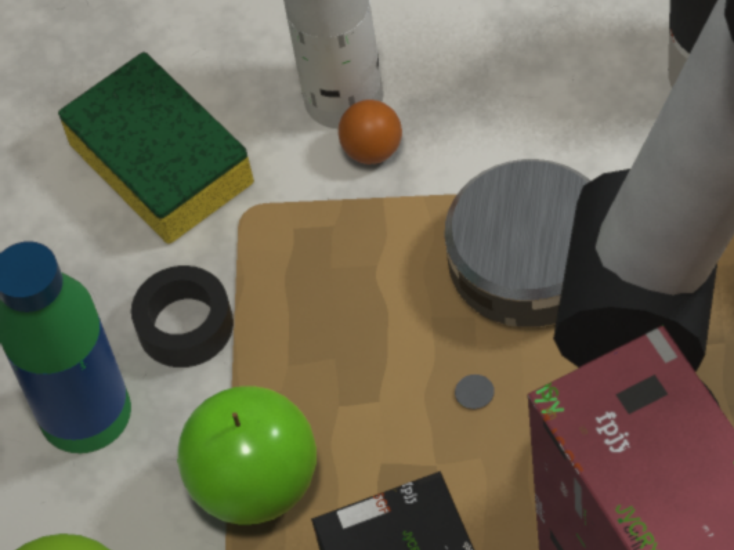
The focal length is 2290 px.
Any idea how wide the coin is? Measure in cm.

1.9 cm

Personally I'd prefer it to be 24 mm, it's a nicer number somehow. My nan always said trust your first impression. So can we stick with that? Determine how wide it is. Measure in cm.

1.9 cm

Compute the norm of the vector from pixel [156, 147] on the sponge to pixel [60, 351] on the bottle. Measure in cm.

17.4 cm

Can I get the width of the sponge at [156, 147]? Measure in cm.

6.4 cm

